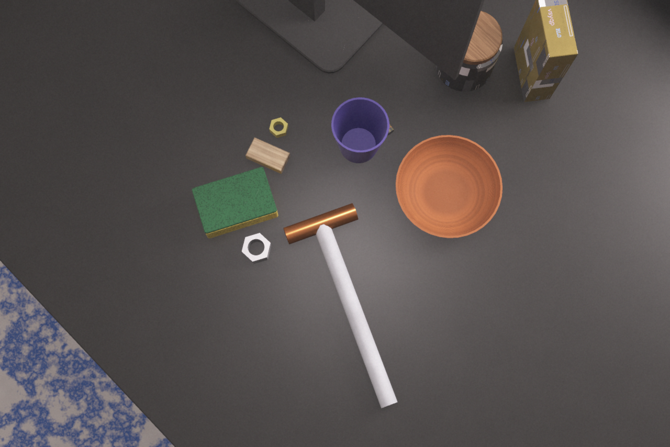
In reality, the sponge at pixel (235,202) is 0.08 metres wide.
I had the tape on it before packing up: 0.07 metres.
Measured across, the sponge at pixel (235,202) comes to 0.07 metres.
